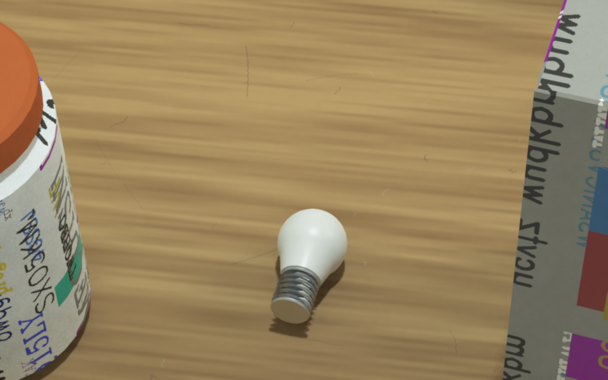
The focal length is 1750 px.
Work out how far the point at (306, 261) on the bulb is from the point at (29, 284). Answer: My estimate is 9.5 cm.
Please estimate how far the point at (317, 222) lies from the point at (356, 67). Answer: ~9.8 cm
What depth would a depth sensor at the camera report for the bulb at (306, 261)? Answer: Around 58.2 cm.
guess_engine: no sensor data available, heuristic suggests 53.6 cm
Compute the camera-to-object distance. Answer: Maybe 58.2 cm.
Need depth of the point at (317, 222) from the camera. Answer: 58.7 cm from the camera.
